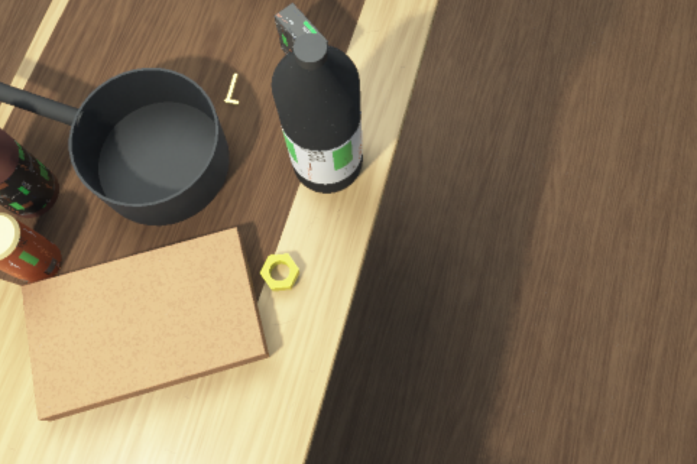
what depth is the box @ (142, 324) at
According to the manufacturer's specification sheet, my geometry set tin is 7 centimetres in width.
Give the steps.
Real size ~ 15.2 cm
Edge pixels: (121, 258), (156, 389)
Size in pixels = sqrt((156 - 121)**2 + (389 - 258)**2) = 136 px
Focal length ~ 830 px
Depth = focal length * real size / size in pixels = 830 * 15.2 / 136 = 92.8 cm
